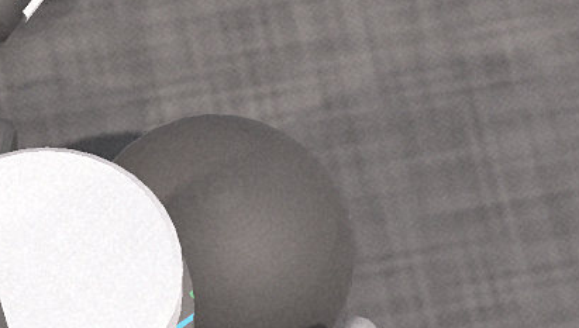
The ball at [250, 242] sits 117 cm from the camera.
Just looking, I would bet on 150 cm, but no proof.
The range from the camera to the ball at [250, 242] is 117 cm.
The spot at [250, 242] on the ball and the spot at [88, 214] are 9.3 cm apart.
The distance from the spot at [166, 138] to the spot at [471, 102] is 10.7 cm.
